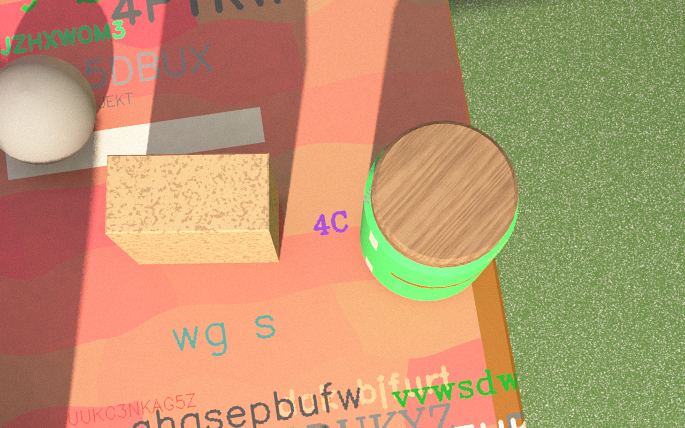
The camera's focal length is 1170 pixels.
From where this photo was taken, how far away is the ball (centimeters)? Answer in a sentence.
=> The scene depth at the ball is 57.7cm.
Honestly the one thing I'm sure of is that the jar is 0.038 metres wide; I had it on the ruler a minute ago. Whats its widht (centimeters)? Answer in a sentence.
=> Measured across, the jar comes to 3.8cm.
